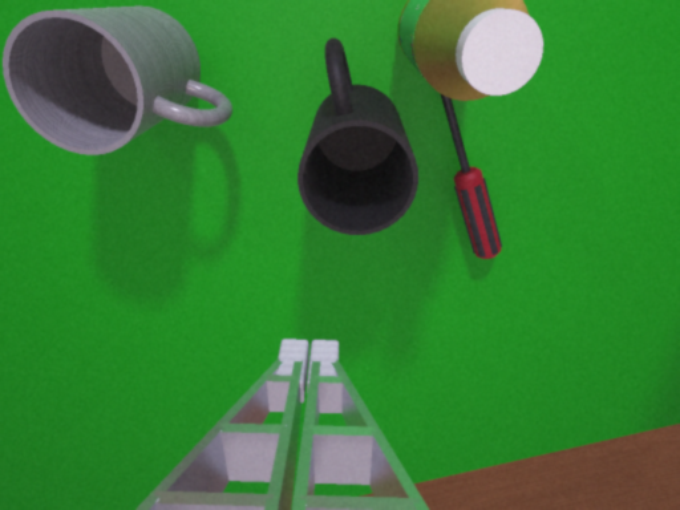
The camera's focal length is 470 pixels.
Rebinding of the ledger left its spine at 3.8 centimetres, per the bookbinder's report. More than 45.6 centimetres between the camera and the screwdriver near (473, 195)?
no
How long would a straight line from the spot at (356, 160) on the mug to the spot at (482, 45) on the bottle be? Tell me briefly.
Roughly 19 centimetres in a straight line.
